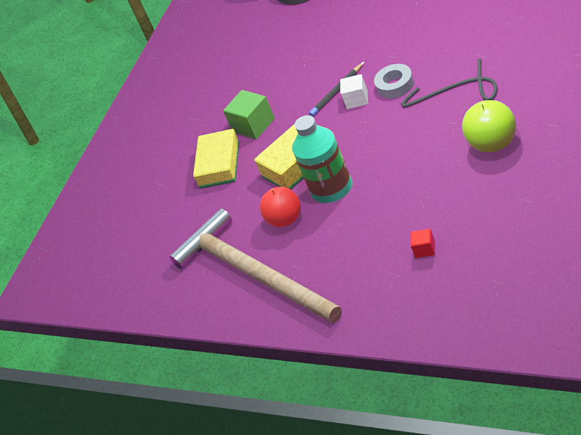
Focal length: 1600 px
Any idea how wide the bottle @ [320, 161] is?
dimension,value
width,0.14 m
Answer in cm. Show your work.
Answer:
Real span ≈ 14.0 cm (from the question)
There's nothing to calculate: the width is 14.0 cm.
